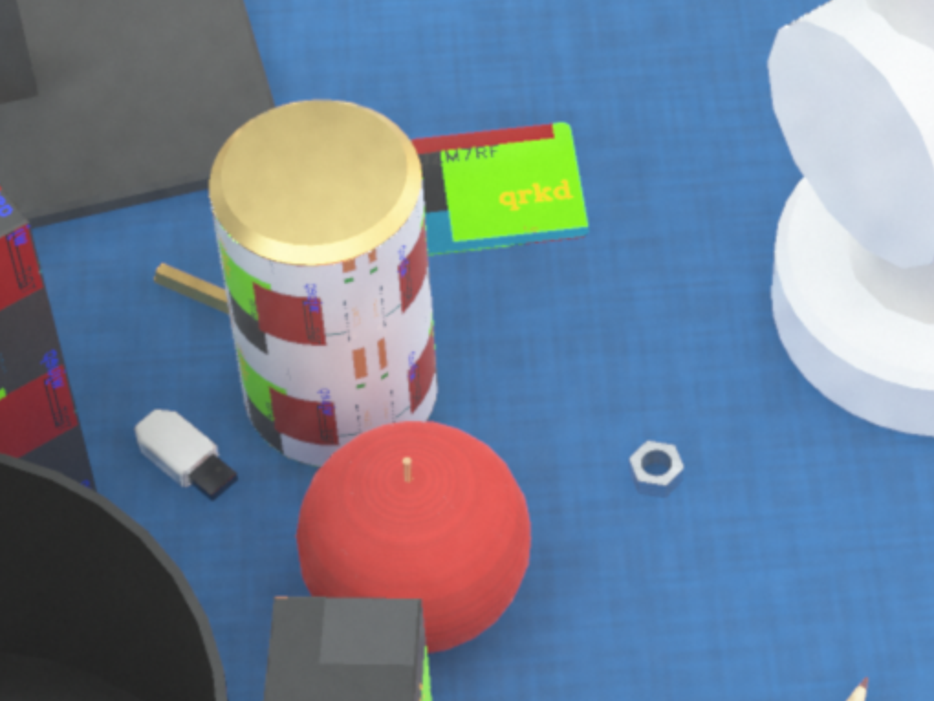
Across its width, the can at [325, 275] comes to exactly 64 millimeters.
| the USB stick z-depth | 969 millimeters |
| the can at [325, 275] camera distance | 888 millimeters |
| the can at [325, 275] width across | 64 millimeters |
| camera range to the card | 1053 millimeters |
